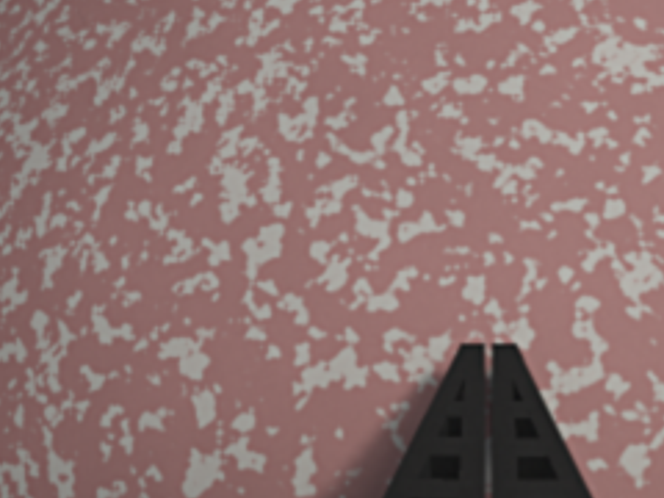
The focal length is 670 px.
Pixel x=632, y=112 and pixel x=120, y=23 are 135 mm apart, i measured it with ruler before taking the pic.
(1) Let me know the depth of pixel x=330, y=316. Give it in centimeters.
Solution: 12.2cm.
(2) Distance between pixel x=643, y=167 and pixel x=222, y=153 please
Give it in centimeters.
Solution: 8.7cm.
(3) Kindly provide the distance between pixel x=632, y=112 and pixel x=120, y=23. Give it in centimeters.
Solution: 13.5cm.
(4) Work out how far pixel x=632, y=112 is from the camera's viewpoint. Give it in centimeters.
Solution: 12cm.
